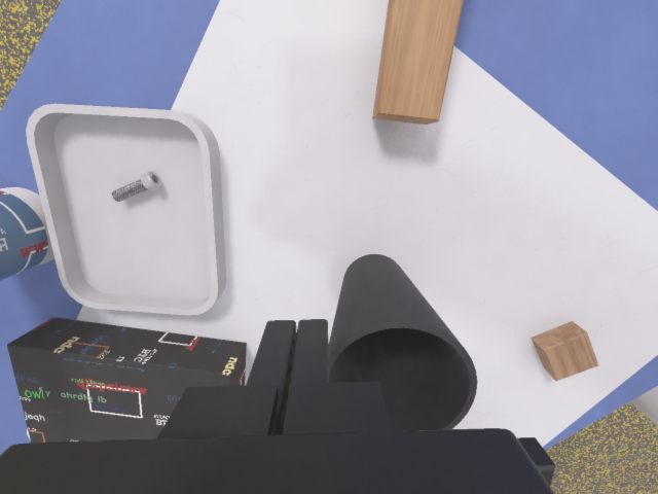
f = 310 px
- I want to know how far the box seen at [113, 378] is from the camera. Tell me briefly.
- 228 millimetres.
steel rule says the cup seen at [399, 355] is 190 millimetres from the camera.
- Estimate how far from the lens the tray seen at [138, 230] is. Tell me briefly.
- That's 229 millimetres.
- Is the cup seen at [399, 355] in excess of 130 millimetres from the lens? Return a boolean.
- True
